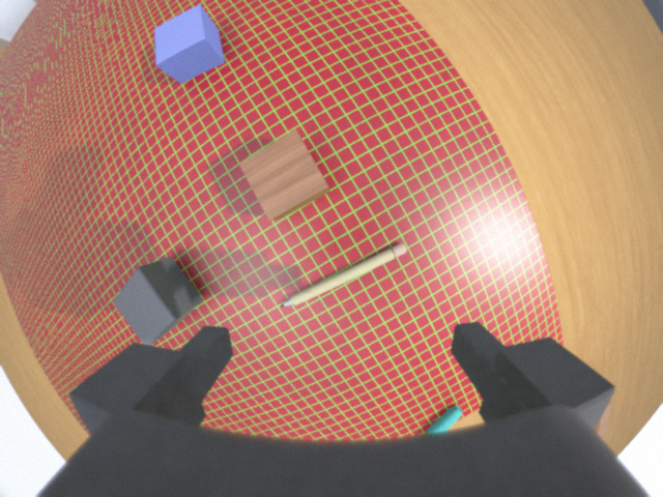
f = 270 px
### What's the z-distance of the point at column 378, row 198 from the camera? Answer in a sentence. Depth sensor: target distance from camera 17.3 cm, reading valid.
That's 17.3 cm.

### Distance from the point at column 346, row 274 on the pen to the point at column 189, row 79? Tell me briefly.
19.2 cm

